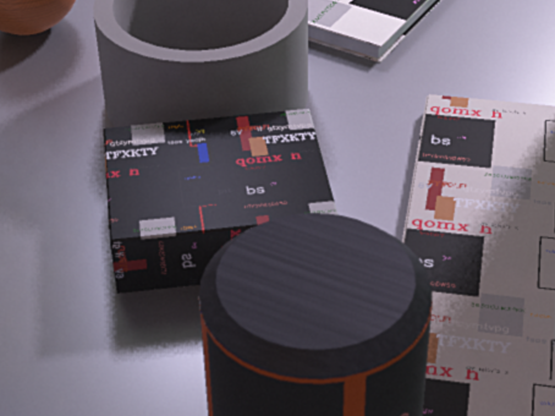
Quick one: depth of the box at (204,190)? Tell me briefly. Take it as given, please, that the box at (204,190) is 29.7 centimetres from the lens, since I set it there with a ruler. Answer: The answer is 29.7 centimetres.
